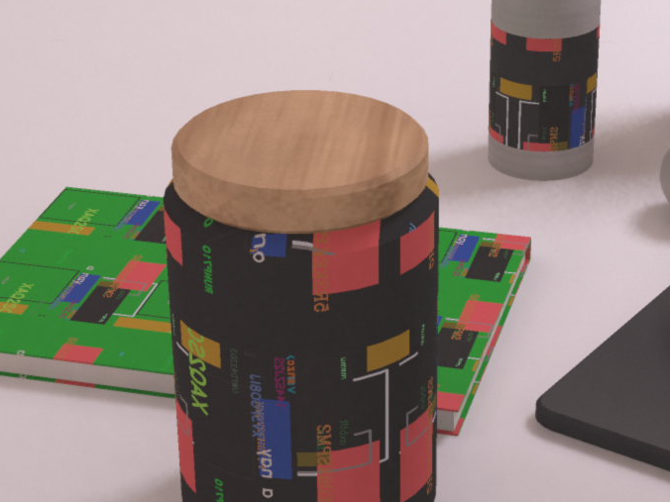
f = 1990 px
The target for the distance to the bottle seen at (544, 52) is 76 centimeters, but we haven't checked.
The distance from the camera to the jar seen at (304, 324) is 61 centimeters.
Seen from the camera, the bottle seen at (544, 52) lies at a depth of 90 centimeters.
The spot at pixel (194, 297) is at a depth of 63 centimeters.
